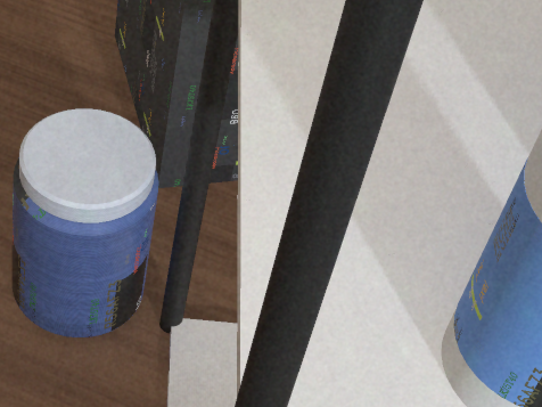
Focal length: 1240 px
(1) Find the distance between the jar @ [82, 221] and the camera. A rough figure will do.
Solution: About 65 centimetres.
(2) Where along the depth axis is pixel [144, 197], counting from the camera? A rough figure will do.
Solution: About 66 centimetres.
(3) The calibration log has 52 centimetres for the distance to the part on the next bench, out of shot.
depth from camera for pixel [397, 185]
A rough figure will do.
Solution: About 45 centimetres.
